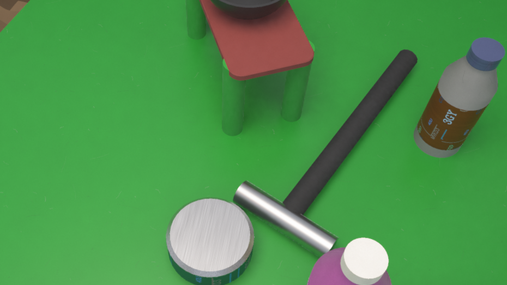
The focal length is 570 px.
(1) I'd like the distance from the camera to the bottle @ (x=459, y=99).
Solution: Approximately 551 mm.
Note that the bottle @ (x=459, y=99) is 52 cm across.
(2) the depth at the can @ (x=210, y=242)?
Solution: It's about 542 mm away.
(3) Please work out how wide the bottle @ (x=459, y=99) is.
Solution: 52 cm can't be right. It looks like about 52 mm.
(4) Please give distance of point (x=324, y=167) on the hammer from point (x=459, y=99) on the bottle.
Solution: Close to 146 mm.
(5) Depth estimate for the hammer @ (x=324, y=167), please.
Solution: I'd say 596 mm.
